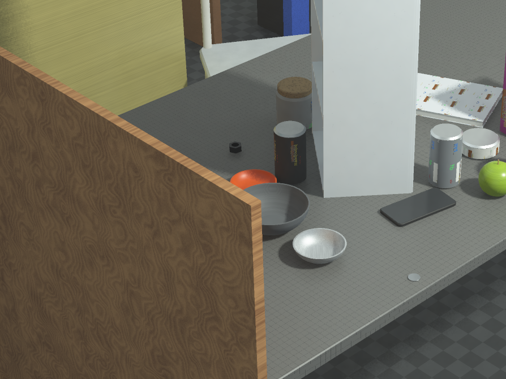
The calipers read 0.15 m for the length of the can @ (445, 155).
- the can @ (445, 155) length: 0.15 m.
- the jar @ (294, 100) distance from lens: 3.07 m.
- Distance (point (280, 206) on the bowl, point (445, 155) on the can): 0.39 m.
